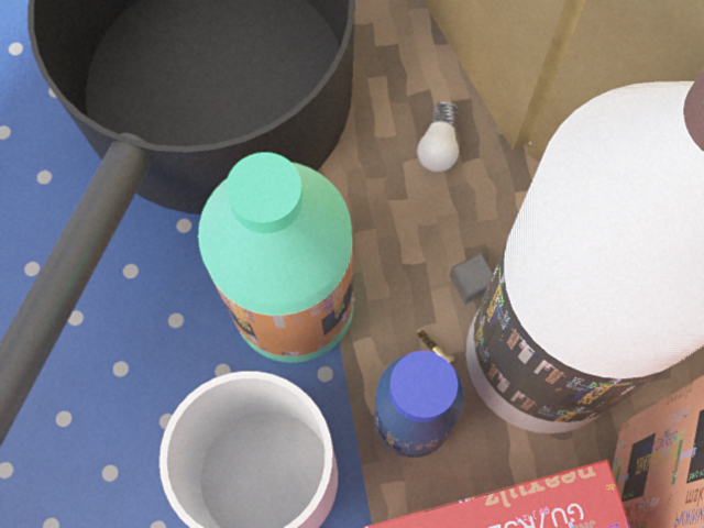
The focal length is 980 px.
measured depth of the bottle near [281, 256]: 41.2 cm
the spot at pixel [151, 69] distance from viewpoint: 59.6 cm
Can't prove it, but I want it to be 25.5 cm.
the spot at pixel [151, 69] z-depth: 59.6 cm
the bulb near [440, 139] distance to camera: 55.8 cm
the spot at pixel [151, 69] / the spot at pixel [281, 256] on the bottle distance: 23.6 cm
